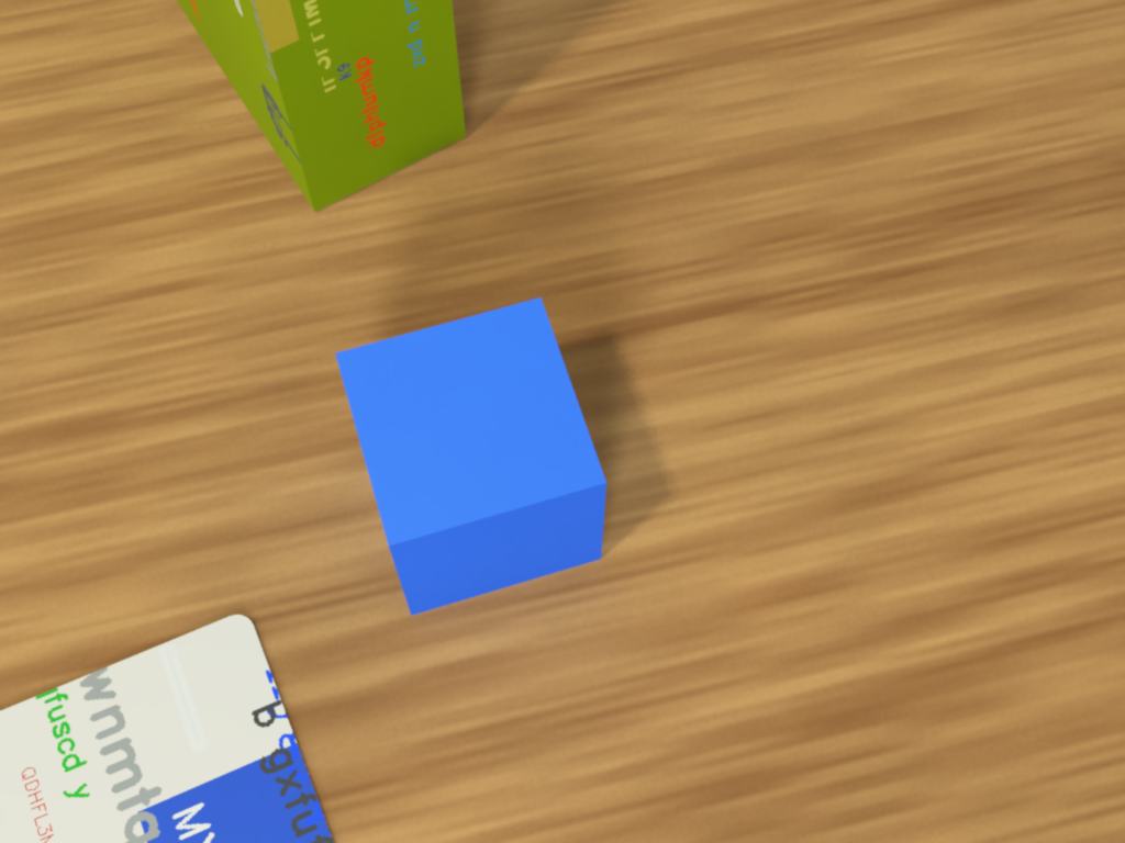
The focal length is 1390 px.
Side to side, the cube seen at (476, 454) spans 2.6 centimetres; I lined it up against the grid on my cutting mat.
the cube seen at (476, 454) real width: 2.6 centimetres.
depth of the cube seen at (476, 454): 16.4 centimetres.
